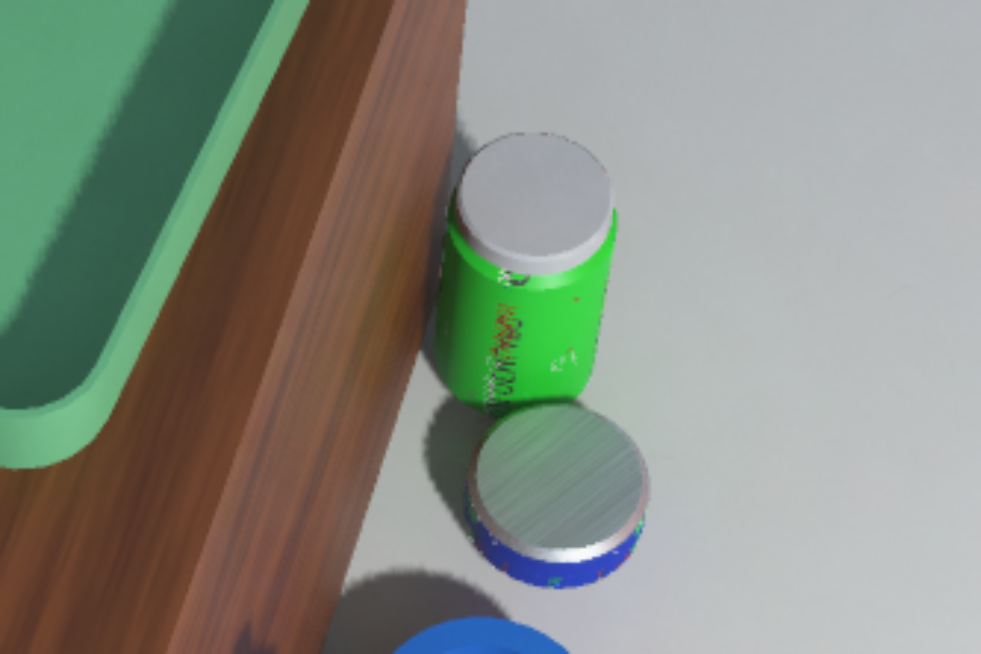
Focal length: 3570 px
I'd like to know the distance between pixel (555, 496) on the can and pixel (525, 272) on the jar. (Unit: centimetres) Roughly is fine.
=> 12
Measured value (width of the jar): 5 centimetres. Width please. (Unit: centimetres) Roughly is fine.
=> 5
